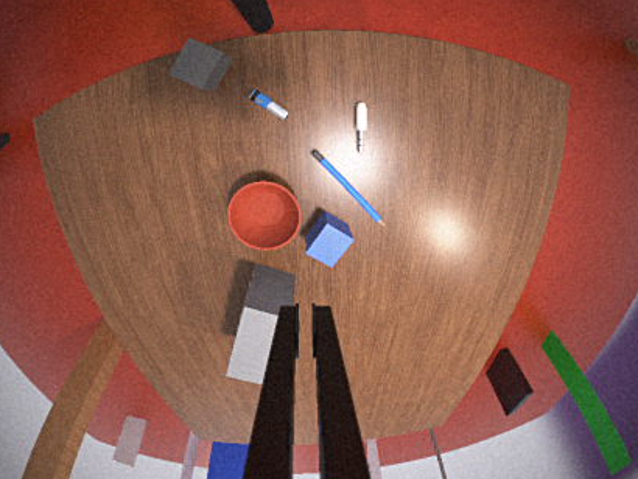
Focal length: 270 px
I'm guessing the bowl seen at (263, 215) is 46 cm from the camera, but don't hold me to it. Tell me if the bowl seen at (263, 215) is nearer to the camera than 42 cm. yes
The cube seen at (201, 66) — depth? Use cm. about 23 cm
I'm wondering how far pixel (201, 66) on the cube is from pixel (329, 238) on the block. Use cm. about 25 cm
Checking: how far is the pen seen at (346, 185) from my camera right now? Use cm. about 34 cm
